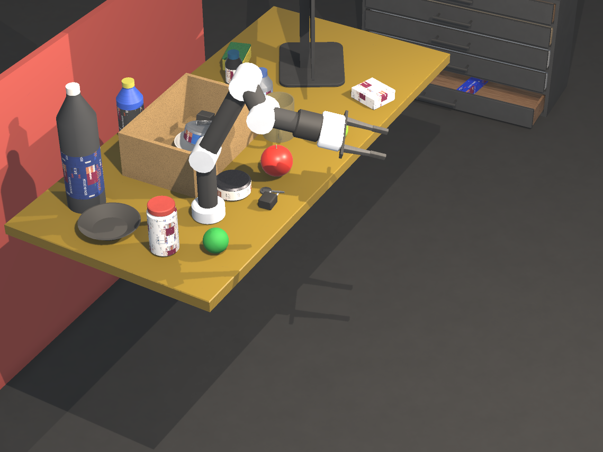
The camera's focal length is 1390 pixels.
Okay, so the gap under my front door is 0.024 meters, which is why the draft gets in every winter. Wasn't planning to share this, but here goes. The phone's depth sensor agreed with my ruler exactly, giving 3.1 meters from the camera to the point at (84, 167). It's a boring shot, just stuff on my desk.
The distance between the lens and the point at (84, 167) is 3.1 meters.
